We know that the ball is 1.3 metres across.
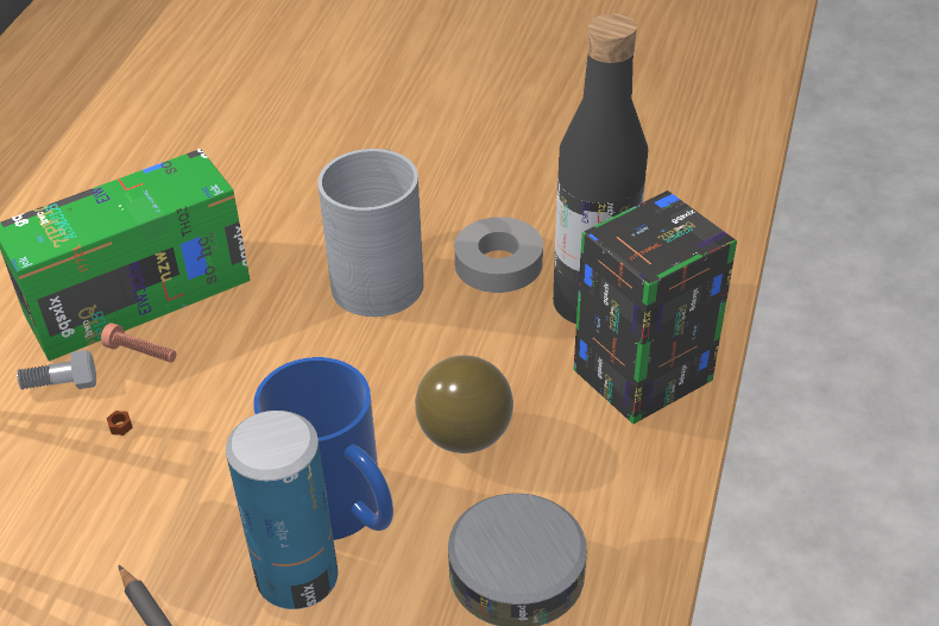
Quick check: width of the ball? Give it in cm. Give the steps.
1.3 metres can't be right, so I'll go by the picture.
Depth: about 85.8 cm
Edges: (415, 404), (512, 404)
Span in pixels = 512 - 415 = 97 px
Focal length: about 1290 px
Physical span = depth * span in pixels / focal length = 85.8 * 97 / 1290 = 6.5 cm
